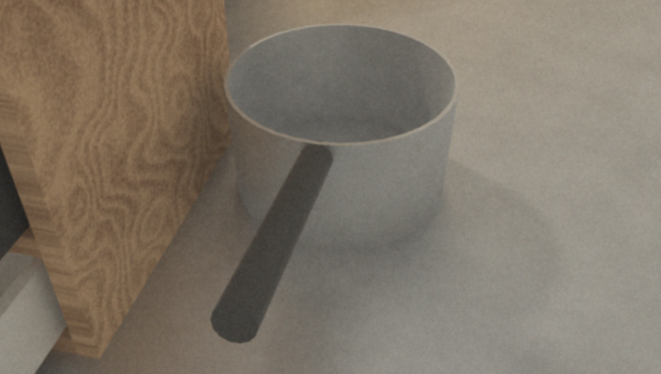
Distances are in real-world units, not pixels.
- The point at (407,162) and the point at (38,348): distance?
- I'd say 25.5 centimeters.
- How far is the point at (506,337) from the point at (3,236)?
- Around 30.1 centimeters.
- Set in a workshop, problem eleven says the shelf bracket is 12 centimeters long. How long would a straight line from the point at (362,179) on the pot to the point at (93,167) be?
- It comes to 17 centimeters.
